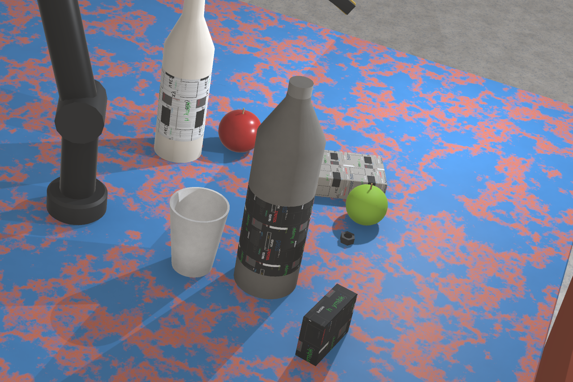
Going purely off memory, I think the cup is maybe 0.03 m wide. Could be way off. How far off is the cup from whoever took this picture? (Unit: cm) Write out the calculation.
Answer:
Real span: about 6.9 cm
Edges: (170, 232), (222, 232)
Span in the image = 222 - 170 = 52 px
Focal length: about 1050 px
Distance = focal length * real span / span in the image = 1050 * 6.9 / 52 = 139.3 cm
